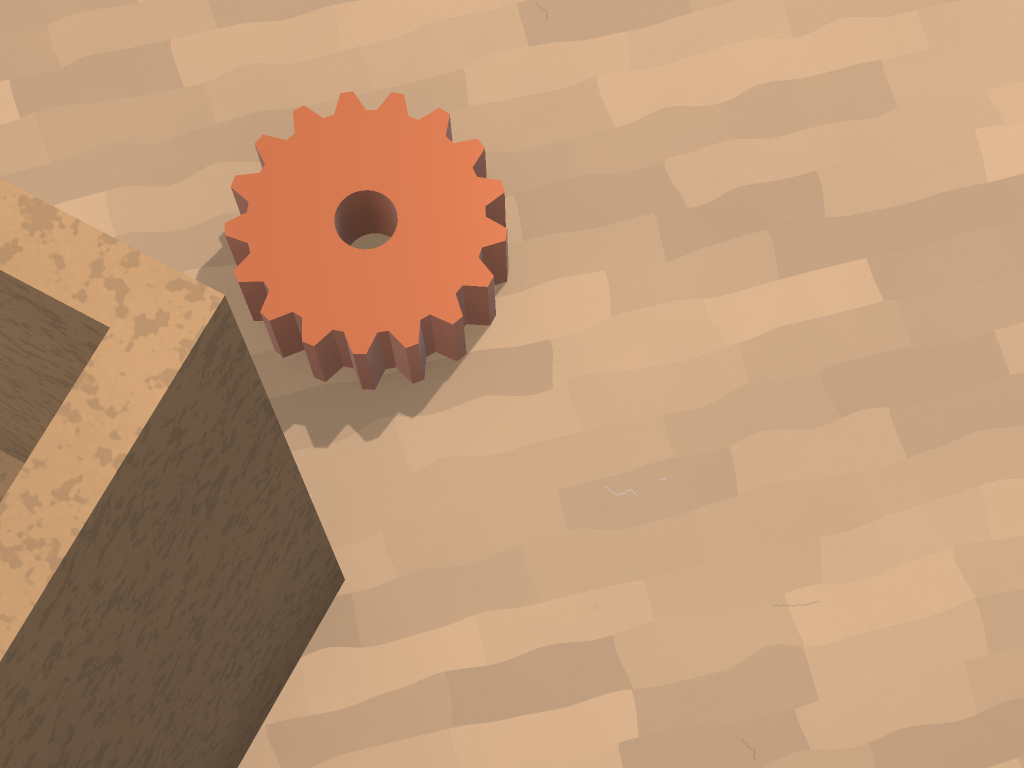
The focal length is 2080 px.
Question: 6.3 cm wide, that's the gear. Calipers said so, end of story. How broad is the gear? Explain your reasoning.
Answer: Actual span = 6.3 cm (given)
No estimate is needed, so the answer is 6.3 cm.
